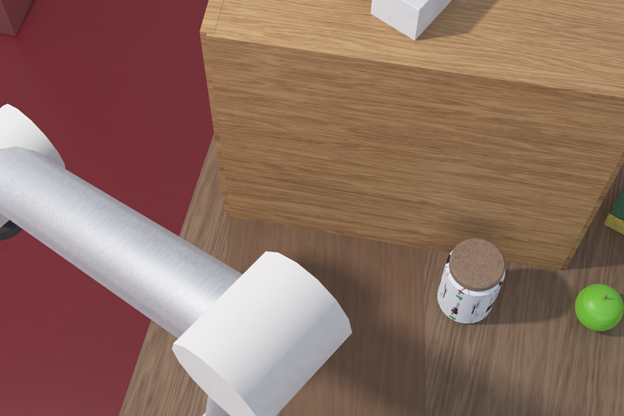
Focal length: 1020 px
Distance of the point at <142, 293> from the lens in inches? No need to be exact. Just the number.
31

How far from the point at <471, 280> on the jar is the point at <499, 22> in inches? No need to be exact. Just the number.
14

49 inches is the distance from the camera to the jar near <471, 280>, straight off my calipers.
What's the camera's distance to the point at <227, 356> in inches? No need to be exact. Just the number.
26

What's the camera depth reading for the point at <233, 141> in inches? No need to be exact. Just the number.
49

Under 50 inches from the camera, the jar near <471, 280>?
yes

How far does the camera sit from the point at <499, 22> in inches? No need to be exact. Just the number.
42

